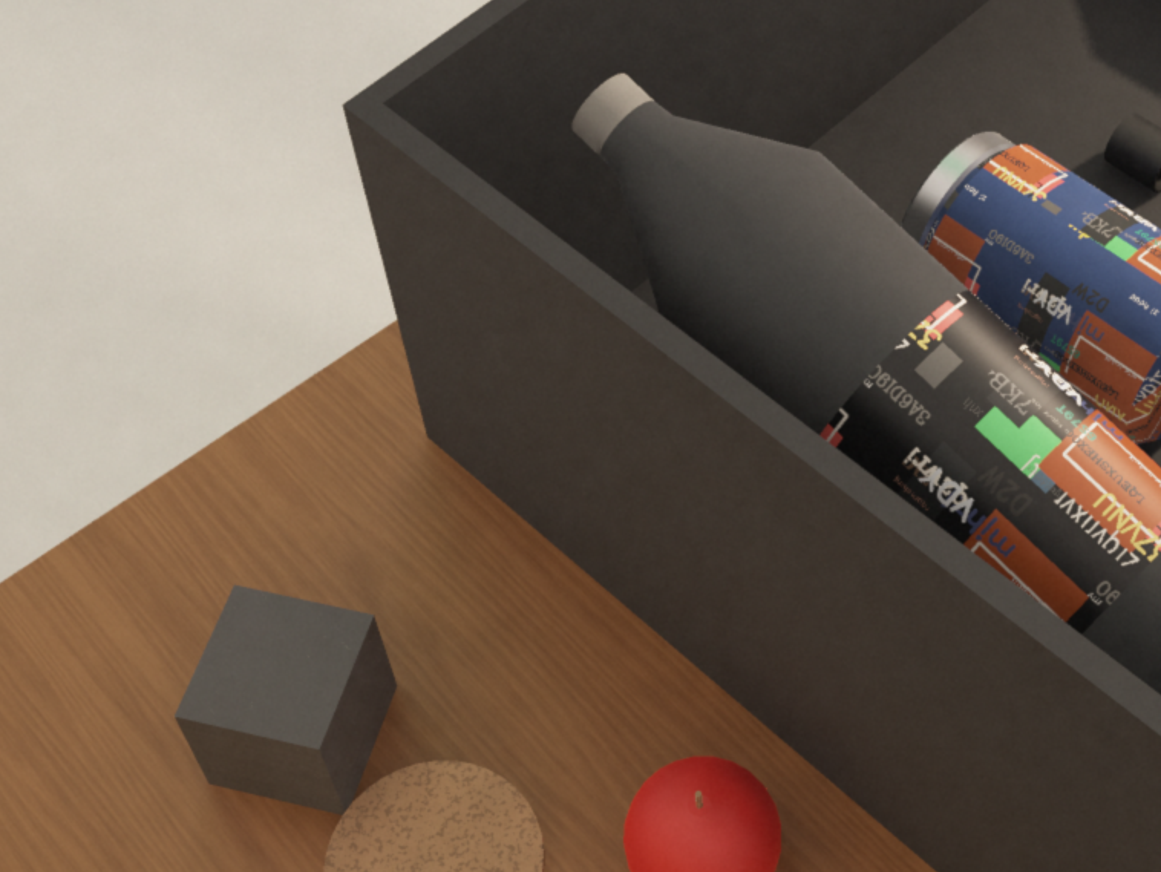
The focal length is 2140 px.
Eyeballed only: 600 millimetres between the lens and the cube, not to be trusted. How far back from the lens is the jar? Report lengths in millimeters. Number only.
912
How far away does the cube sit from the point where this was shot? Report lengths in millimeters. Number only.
824
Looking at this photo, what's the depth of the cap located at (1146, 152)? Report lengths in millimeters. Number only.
1029
